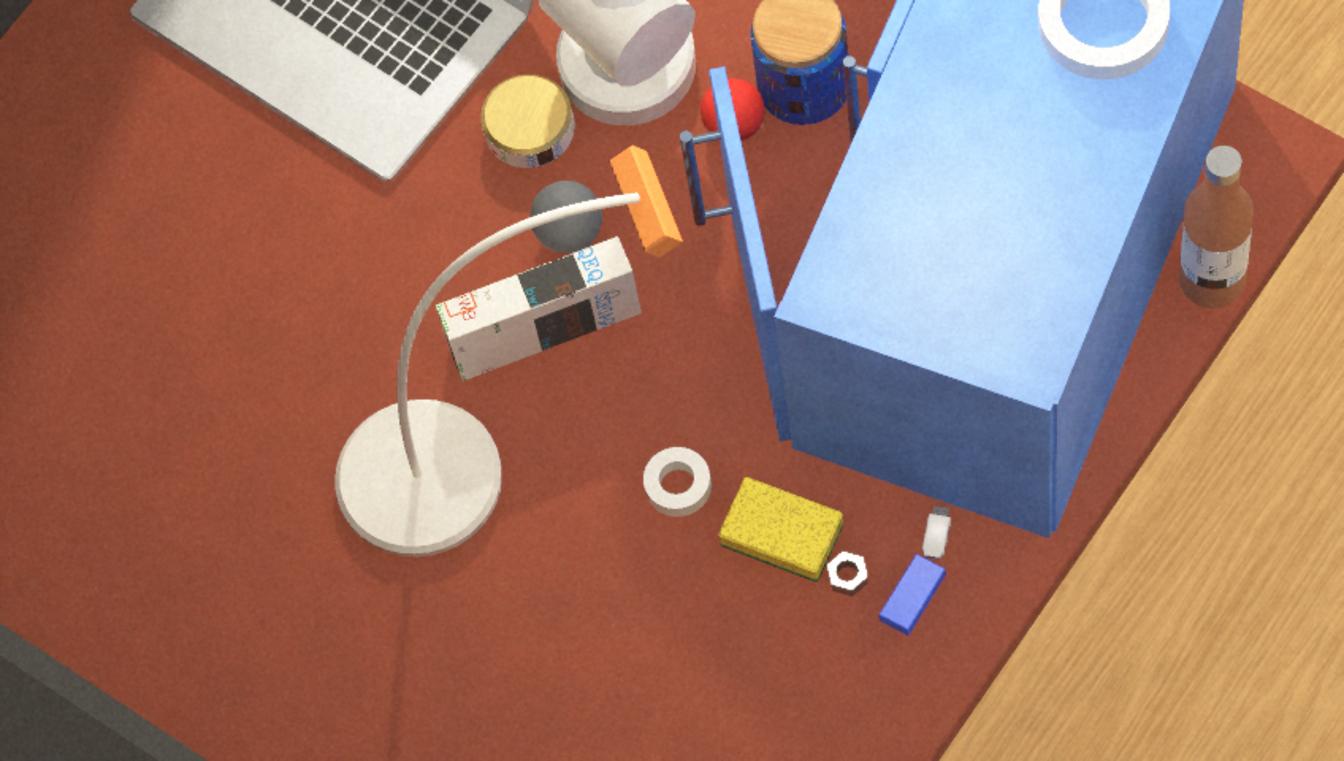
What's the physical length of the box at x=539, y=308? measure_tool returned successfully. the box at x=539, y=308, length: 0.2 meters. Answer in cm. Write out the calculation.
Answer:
Real size: about 20.0 cm (as stated)
No estimate is needed, so the answer is 20.0 cm.
